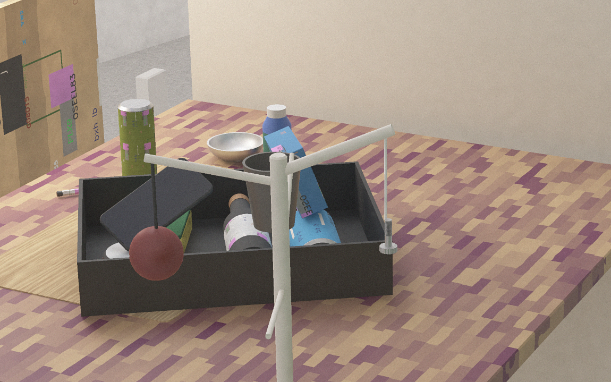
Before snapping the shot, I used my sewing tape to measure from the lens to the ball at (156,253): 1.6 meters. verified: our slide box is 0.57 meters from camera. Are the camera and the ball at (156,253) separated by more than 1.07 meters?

yes

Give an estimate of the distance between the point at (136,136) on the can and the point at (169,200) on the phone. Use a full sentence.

The straight-line distance between the point at (136,136) on the can and the point at (169,200) on the phone is 0.24 meters.

